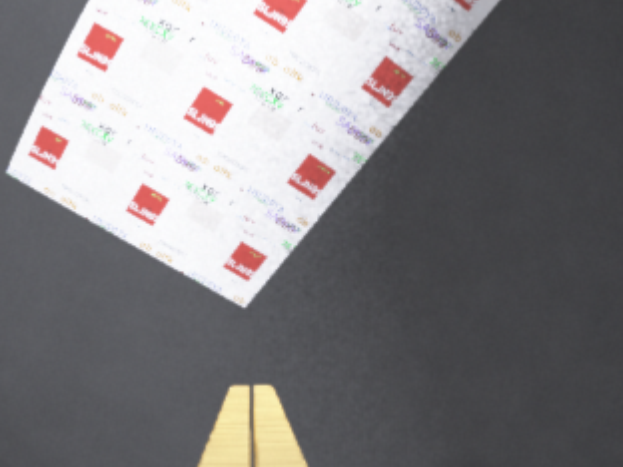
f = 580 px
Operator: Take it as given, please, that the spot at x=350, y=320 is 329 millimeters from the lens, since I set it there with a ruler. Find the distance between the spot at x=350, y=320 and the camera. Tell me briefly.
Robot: Along the camera's viewing axis, the spot at x=350, y=320 is 329 millimeters out.
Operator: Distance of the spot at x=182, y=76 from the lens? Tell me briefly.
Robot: The camera is separated from the spot at x=182, y=76 by 258 millimeters.
